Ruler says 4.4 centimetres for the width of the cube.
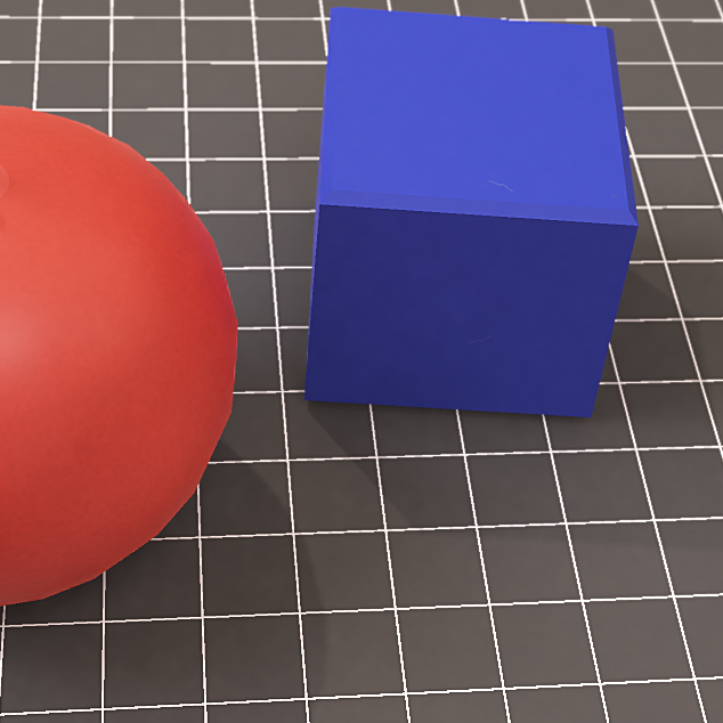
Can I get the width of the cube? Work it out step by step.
Actual size ≈ 4.4 cm (your figure)
Answer: 4.4 cm
